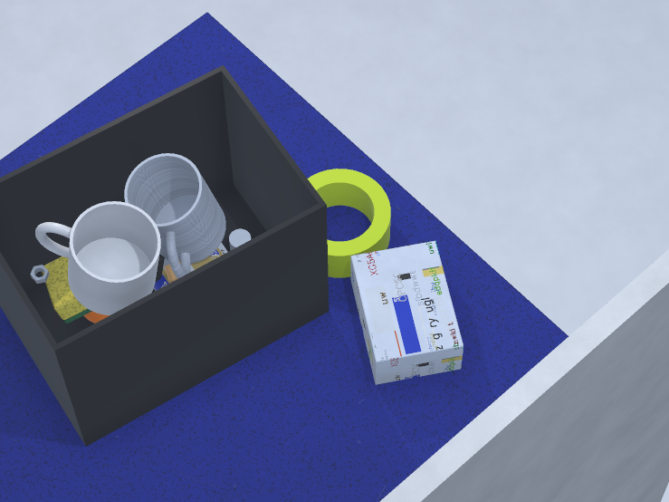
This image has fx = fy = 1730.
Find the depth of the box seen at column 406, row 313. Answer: 183 cm
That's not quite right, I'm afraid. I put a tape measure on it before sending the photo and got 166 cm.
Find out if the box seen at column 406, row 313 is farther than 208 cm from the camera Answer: no
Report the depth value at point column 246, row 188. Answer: 175 cm
